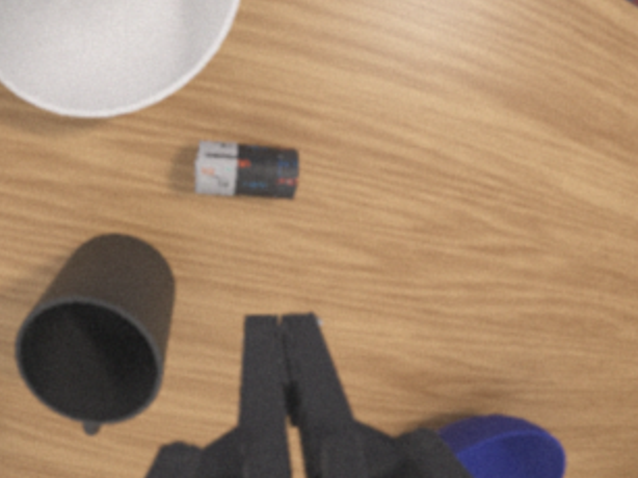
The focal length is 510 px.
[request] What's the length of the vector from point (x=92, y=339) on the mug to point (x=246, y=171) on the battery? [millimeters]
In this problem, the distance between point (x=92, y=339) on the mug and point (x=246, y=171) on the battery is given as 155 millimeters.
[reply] 155
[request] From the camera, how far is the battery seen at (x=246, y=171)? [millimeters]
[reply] 280
